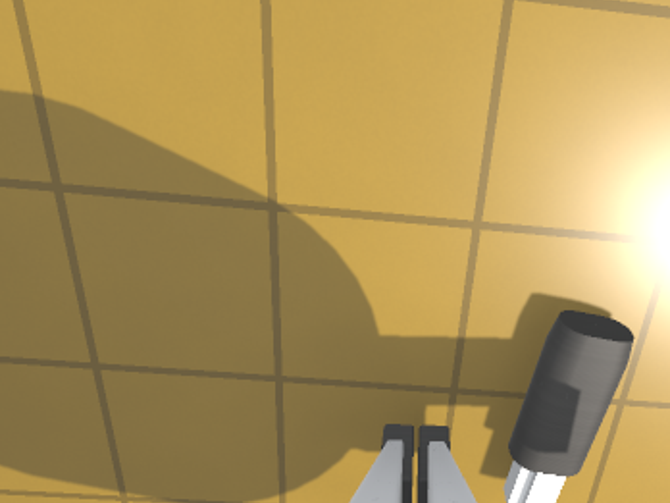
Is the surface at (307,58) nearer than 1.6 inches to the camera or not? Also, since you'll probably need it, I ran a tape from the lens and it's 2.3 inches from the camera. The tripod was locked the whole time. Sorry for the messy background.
No
